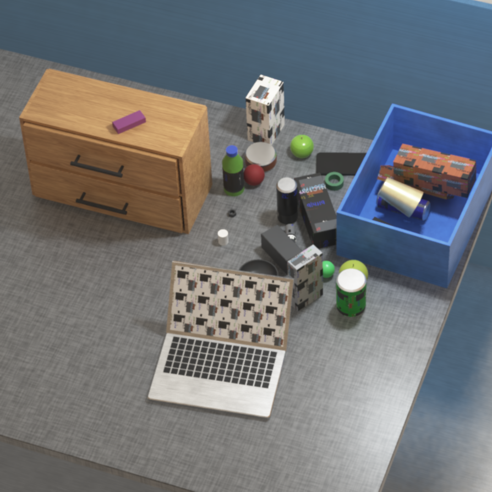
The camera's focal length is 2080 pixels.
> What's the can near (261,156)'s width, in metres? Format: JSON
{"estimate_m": 0.09}
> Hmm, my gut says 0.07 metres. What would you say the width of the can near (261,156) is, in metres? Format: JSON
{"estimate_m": 0.09}
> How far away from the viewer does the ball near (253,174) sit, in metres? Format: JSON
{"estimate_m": 5.46}
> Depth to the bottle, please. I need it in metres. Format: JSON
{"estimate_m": 5.41}
